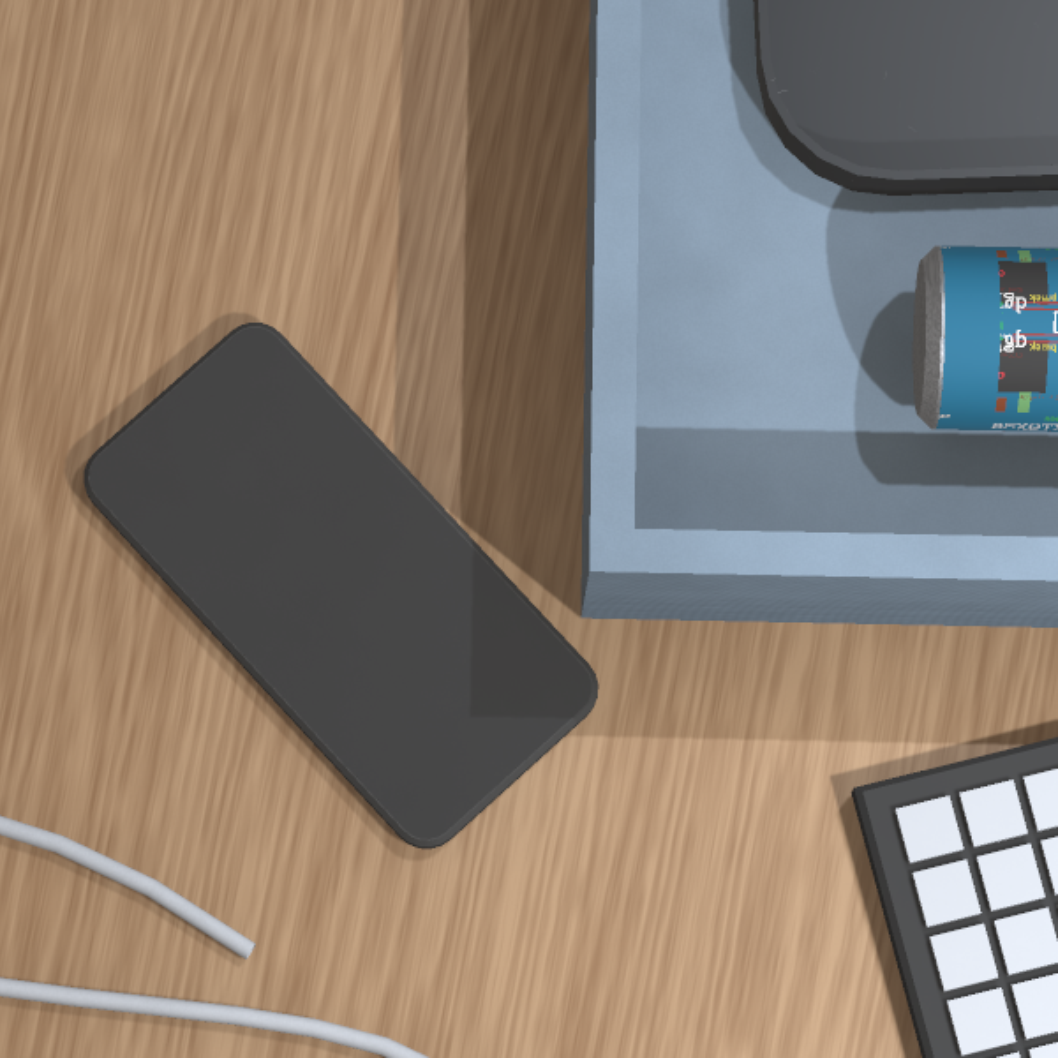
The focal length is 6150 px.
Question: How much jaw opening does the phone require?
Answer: 0.07 m

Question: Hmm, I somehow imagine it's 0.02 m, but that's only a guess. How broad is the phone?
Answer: 0.07 m

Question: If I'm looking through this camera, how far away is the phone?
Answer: 1.79 m

